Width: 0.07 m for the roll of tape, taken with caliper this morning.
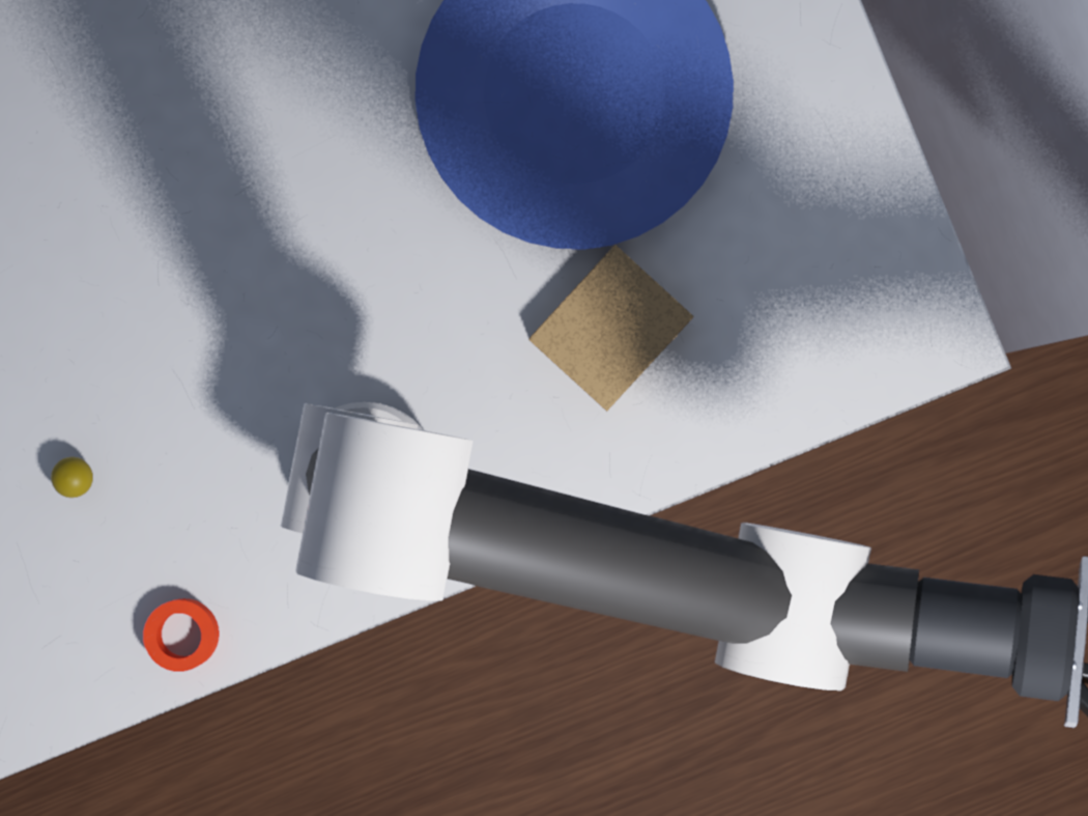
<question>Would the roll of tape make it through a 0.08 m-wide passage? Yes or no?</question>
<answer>yes</answer>
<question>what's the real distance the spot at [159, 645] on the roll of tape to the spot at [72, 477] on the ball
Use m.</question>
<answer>0.17</answer>
